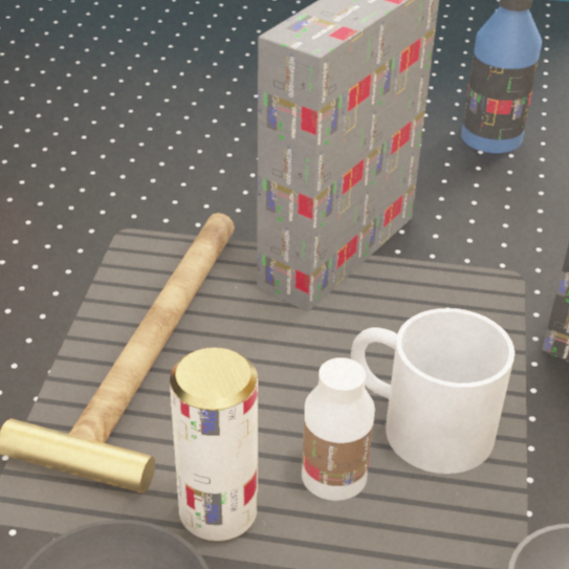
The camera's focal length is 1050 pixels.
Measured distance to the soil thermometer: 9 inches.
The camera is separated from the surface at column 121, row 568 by 26 inches.
